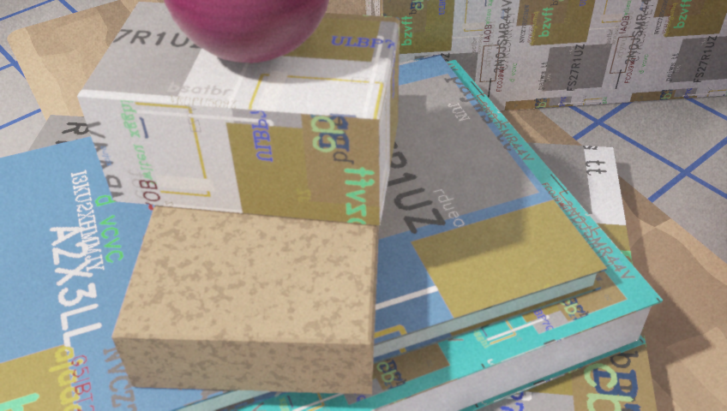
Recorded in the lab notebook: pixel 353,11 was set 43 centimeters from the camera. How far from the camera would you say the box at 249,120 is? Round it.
20 centimeters.
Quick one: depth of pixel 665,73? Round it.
36 centimeters.
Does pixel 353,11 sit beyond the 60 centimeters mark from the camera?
No.
